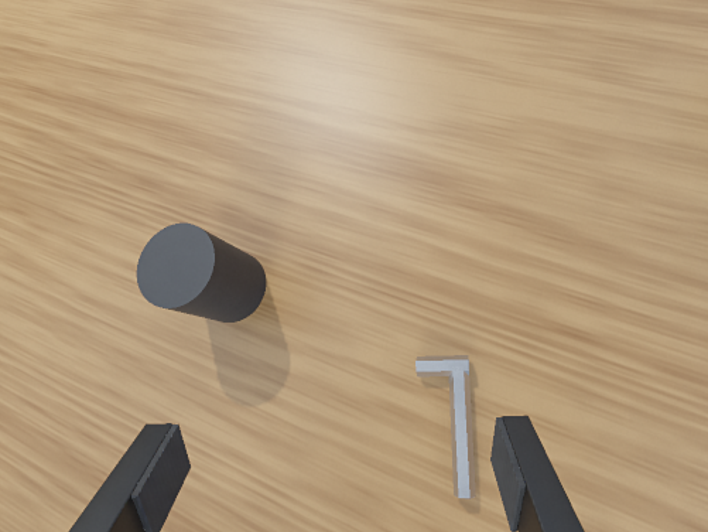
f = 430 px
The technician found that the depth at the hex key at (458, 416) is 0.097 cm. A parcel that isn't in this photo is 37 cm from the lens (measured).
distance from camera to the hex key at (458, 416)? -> That 0.097 cm doesn't fit this picture. I'd estimate 16 cm.
